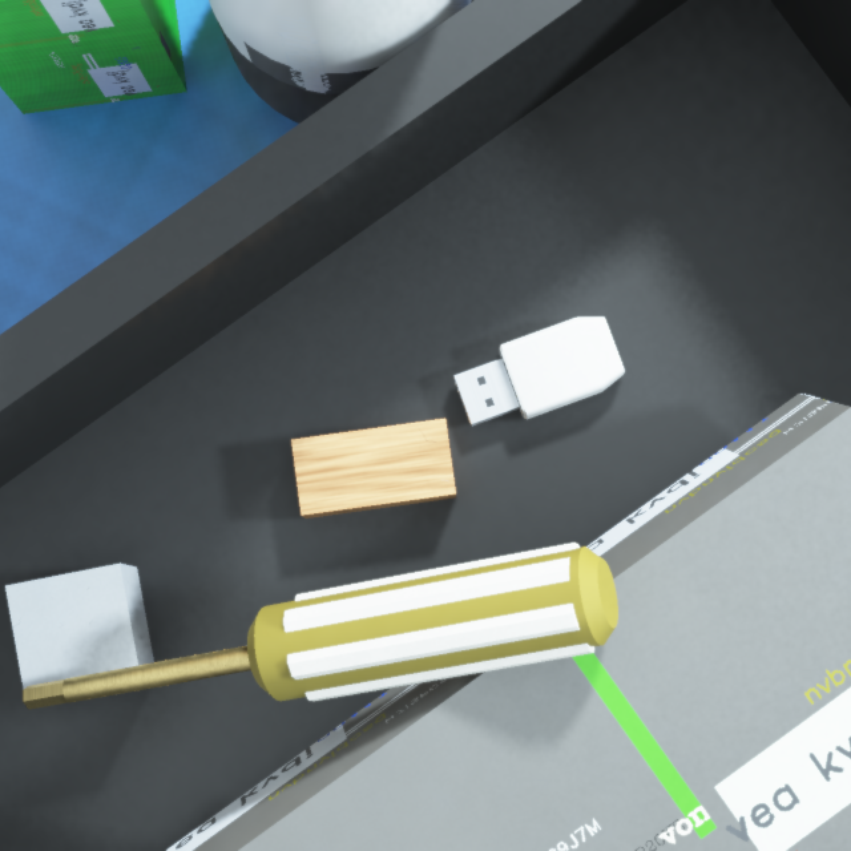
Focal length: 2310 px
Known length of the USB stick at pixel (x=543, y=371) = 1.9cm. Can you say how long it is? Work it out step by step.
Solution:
Physical size = 1.9 cm (from the question)
No estimate is needed, so the answer is 1.9 cm.
